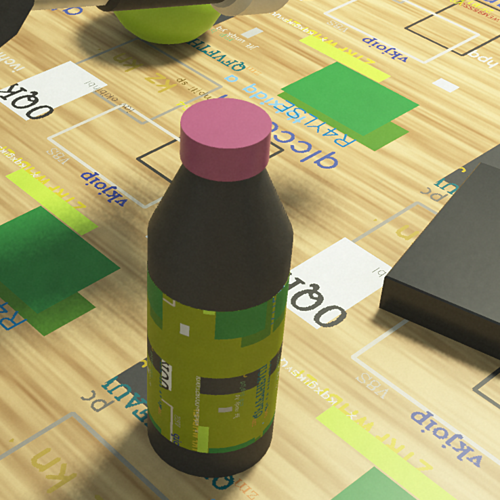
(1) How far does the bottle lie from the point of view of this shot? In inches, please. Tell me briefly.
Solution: The bottle sits about 15.2 inches away.
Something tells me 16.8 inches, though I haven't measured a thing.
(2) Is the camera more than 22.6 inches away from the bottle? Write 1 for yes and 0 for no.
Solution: 0
